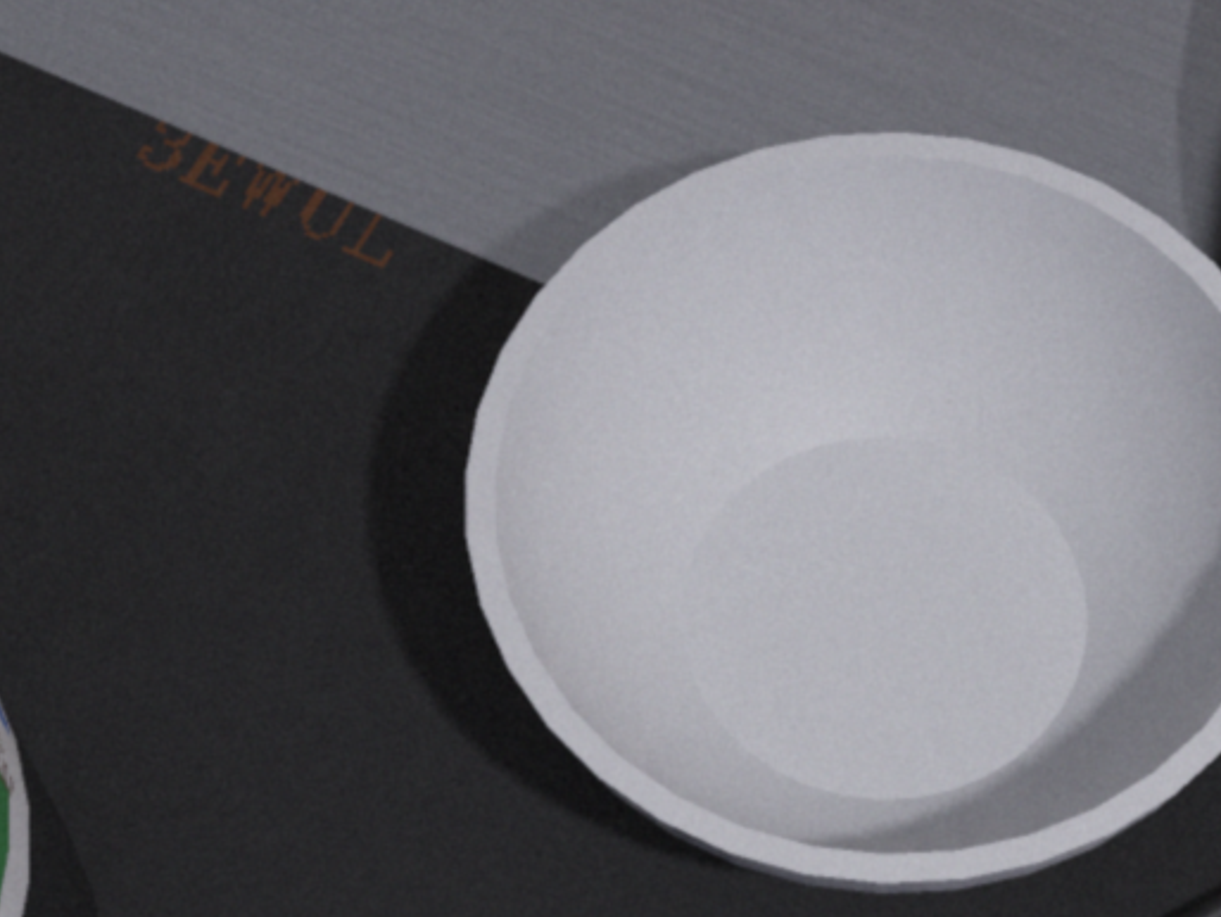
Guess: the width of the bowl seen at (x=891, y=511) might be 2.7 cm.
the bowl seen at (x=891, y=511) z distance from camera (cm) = 36.5
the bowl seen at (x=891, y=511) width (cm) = 8.8
